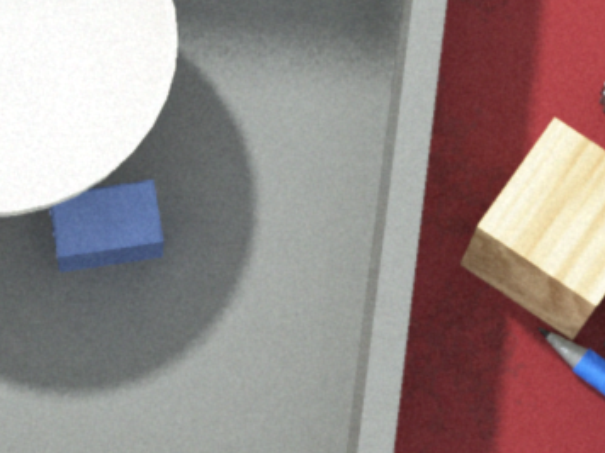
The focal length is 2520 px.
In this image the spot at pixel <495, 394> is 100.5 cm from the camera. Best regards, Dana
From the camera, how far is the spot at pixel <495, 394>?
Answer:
100.5 cm
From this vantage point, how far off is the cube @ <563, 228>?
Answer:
97 cm
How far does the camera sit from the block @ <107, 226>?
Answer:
98.6 cm
